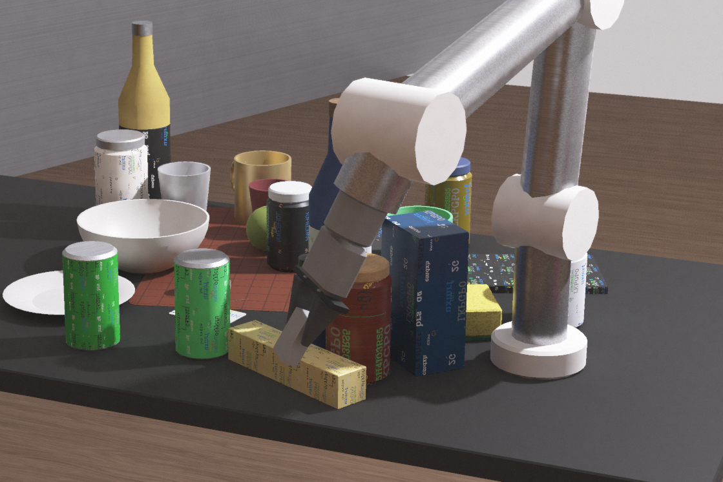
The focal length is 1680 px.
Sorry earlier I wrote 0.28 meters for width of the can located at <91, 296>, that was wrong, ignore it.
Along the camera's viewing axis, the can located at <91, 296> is 2 meters out.
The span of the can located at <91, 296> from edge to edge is 0.07 meters.
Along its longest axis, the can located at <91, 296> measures 0.13 meters.
